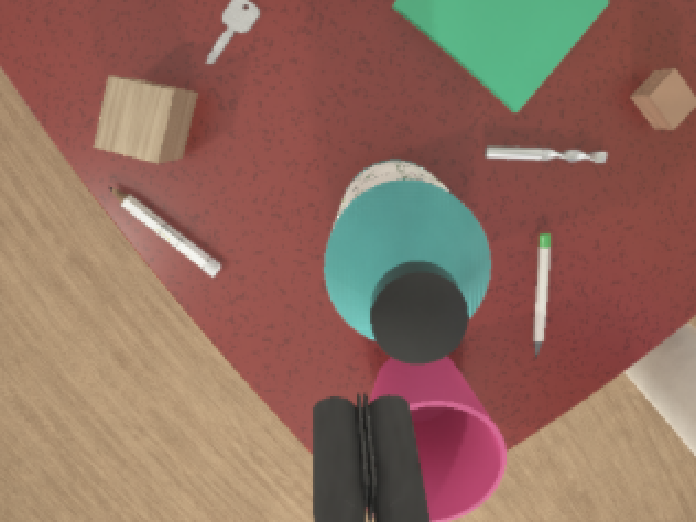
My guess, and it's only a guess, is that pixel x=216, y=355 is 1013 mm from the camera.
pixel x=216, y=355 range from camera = 1121 mm
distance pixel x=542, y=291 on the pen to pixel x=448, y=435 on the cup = 114 mm
